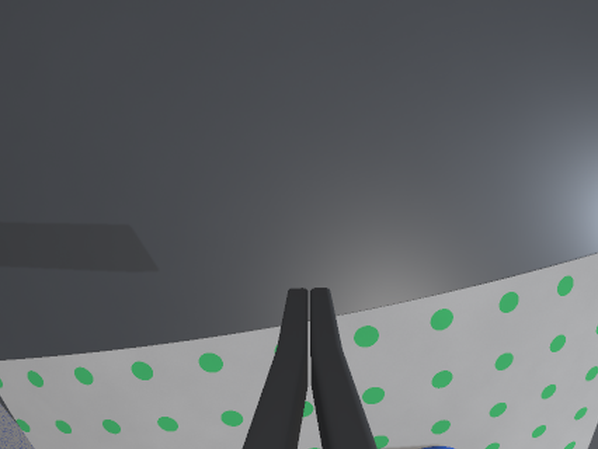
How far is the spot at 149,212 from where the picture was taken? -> 136 millimeters
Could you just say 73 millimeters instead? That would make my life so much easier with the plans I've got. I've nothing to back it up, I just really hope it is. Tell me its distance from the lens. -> 136 millimeters
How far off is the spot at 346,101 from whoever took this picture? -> 128 millimeters
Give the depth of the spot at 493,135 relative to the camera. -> 132 millimeters
